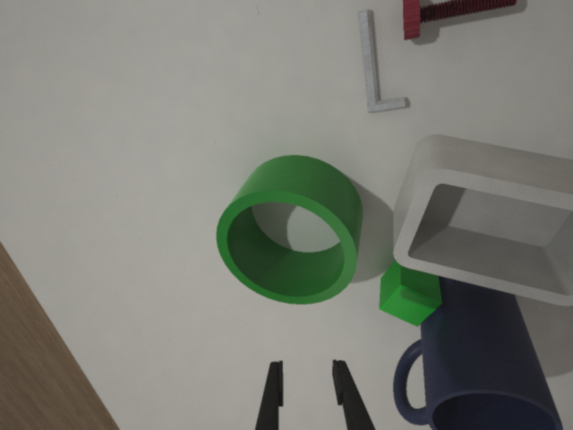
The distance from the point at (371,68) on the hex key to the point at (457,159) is 66 mm.
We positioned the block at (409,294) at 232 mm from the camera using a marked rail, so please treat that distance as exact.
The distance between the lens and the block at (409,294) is 232 mm.
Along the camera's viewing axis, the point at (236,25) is 199 mm out.
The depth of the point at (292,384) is 392 mm.
